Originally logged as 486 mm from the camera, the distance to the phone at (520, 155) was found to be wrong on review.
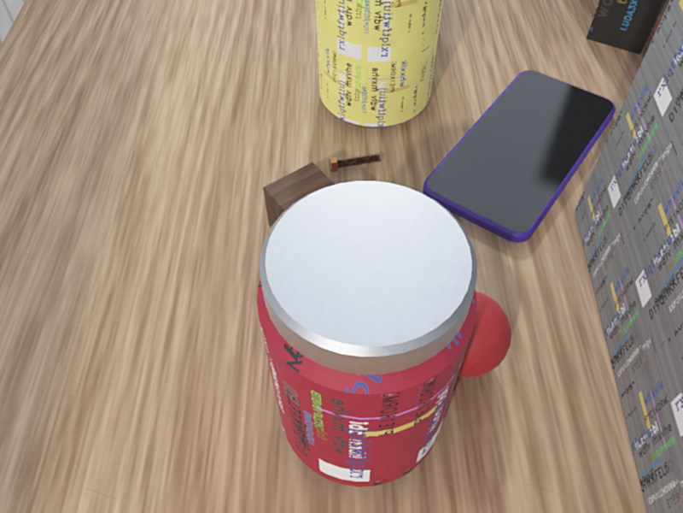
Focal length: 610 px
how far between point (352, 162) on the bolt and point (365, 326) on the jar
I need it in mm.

212 mm

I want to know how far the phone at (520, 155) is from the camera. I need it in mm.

366 mm

